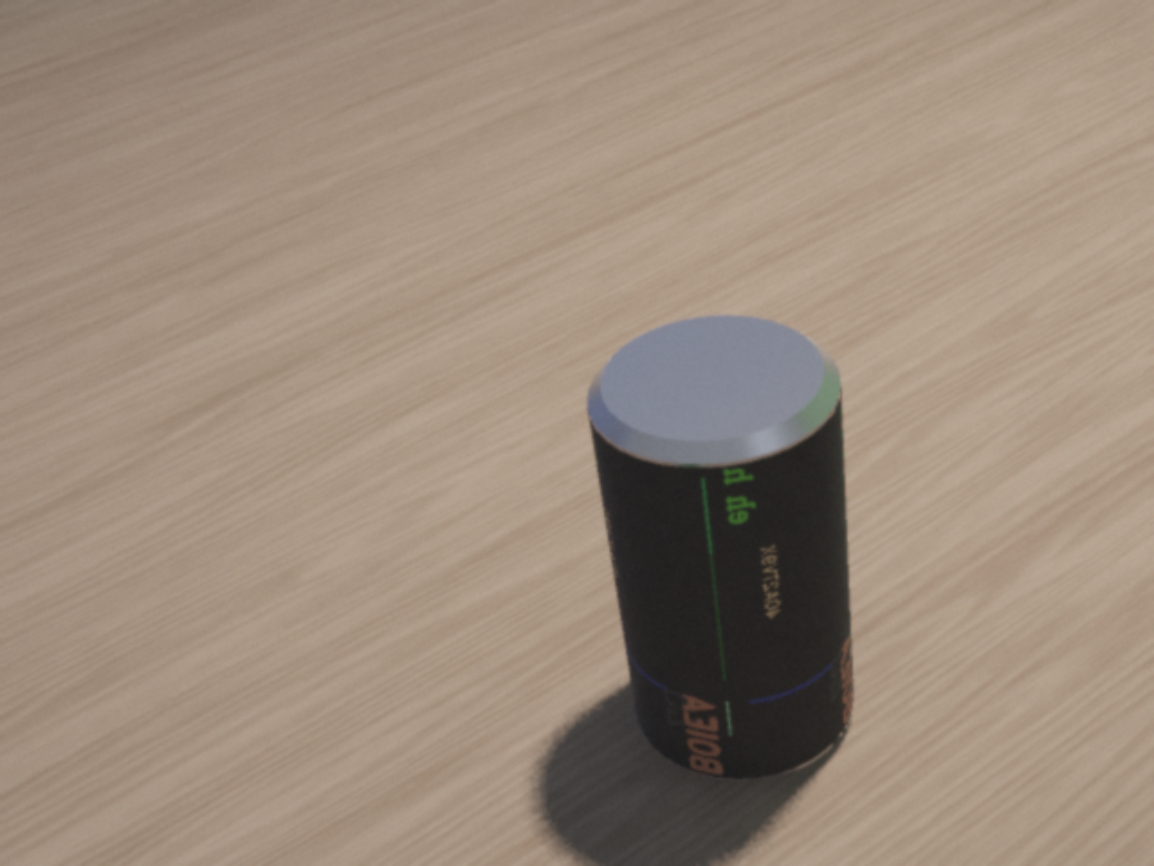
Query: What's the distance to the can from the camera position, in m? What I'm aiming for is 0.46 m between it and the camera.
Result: The depth is 0.382 m.
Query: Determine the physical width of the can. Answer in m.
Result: Close to 0.063 m.
